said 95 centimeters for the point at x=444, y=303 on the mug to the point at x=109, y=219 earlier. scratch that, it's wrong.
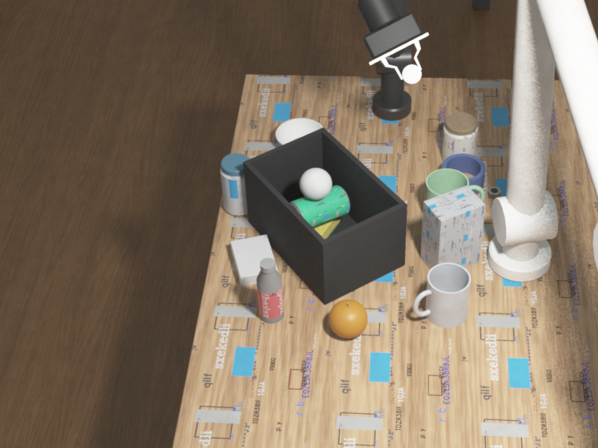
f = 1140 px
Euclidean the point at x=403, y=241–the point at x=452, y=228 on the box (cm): 11
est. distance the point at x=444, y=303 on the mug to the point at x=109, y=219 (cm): 150
